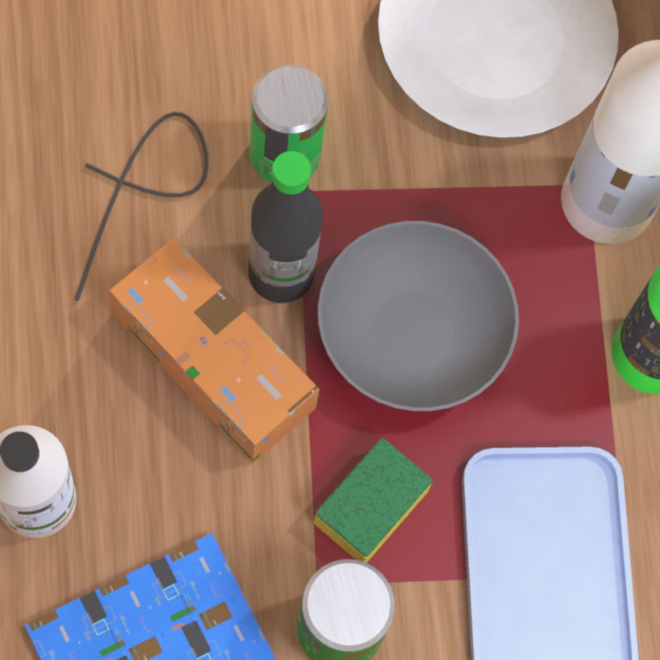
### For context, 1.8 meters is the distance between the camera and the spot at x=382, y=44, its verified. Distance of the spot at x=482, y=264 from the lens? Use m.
It's 1.72 meters away.

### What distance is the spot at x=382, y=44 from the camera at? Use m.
No need to estimate: it's 1.8 meters.

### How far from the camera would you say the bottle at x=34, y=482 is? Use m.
1.53 meters.

